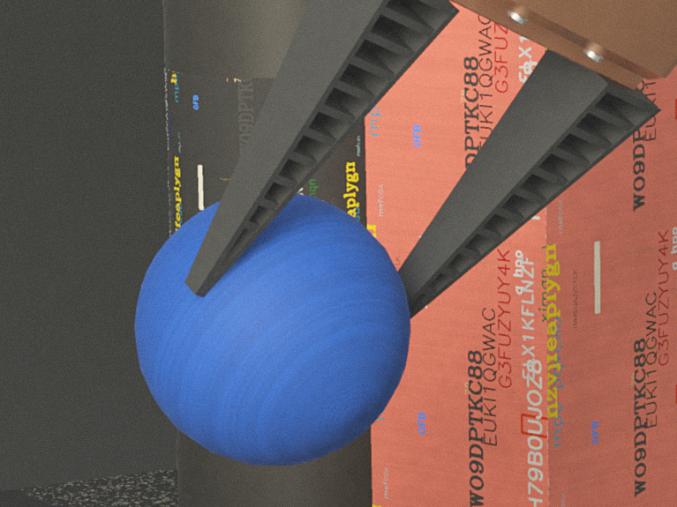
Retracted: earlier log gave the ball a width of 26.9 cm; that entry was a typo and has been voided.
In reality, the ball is 6.5 cm wide.
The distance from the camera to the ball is 79.4 cm.
